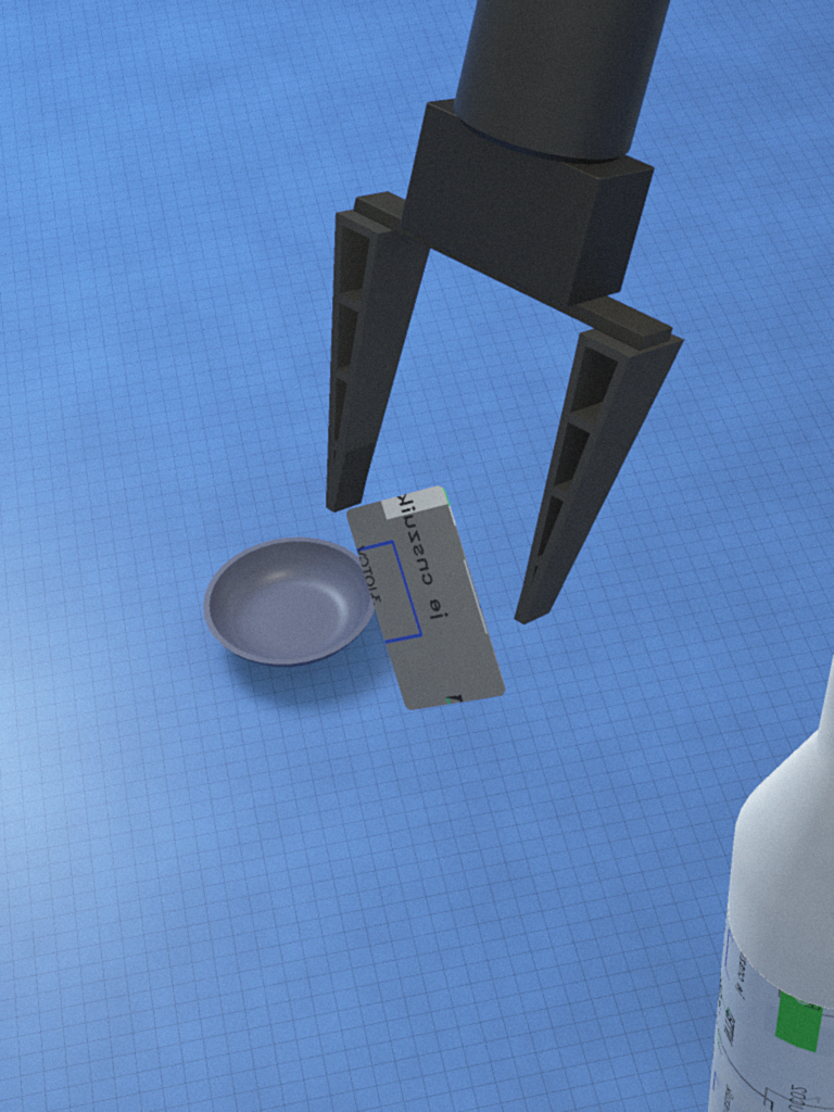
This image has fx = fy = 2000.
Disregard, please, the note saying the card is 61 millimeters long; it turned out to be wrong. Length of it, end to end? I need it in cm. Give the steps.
Distance from the camera ≈ 79.4 cm
Edges: (394, 497), (456, 702)
Apparent size = √((456 − 394)² + (702 − 497)²) = 214 px
Physical size = distance from the camera × apparent size / focal length = 79.4 × 214 / 2000 = 8.5 cm
